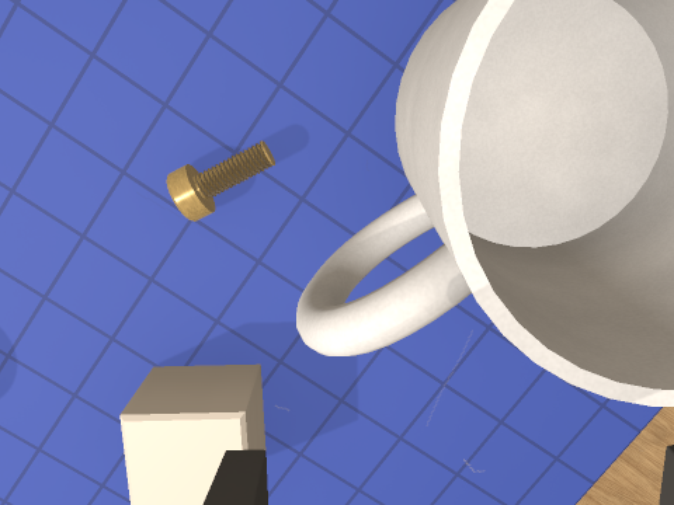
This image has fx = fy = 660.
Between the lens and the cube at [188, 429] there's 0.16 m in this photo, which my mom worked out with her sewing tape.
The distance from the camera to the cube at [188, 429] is 0.16 m.
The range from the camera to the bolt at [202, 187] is 0.166 m.
